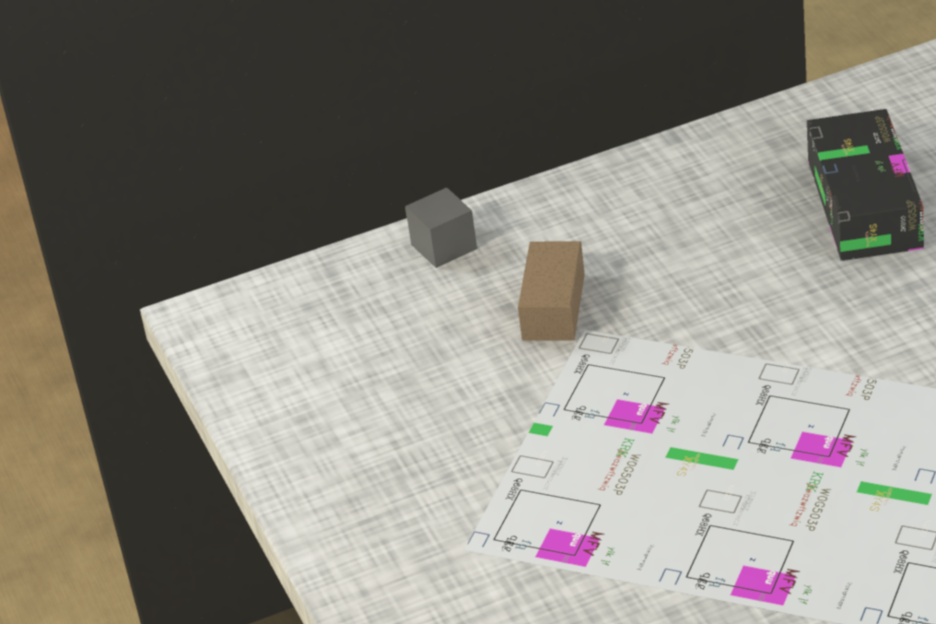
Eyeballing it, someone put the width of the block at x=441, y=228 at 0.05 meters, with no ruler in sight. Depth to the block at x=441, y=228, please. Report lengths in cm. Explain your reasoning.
Real span ≈ 4.7 cm
Opposite edges: (410, 241), (472, 213)
Span in the image = sqrt((472 - 410)^2 + (241 - 213)^2) = 68 px
Focal length ≈ 2760 px
Depth = focal length * real span / span in the image = 2760 * 4.7 / 68 = 190.8 cm
